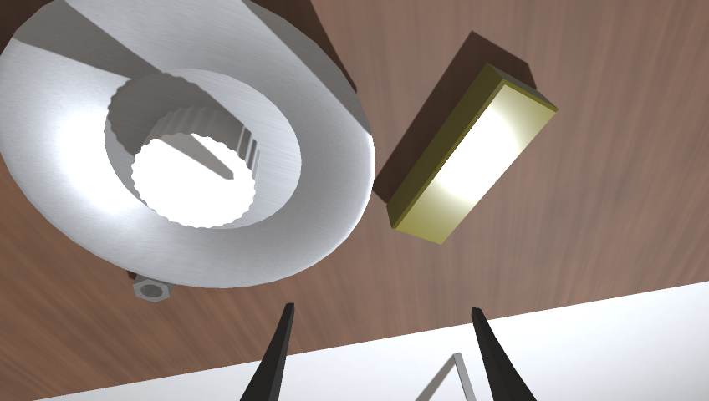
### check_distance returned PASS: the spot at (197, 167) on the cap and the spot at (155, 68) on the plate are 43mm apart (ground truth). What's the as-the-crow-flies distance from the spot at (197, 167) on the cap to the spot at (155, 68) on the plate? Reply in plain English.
Straight-line distance, the spot at (197, 167) on the cap to the spot at (155, 68) on the plate: 43mm.

